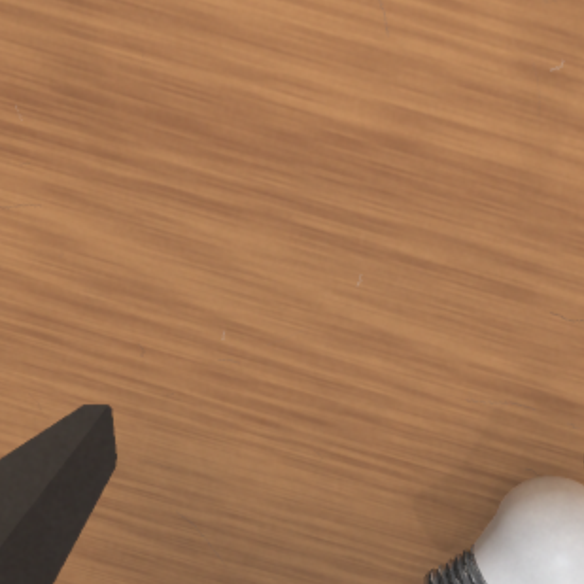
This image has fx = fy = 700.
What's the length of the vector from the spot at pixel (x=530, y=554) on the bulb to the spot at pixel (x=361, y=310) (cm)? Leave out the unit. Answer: 7
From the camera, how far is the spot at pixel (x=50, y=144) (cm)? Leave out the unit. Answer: 16.9
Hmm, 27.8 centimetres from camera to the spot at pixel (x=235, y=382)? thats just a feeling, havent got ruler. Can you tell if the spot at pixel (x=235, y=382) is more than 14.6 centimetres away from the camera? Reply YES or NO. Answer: YES
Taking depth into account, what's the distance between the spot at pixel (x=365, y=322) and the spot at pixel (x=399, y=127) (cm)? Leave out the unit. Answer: 4.9
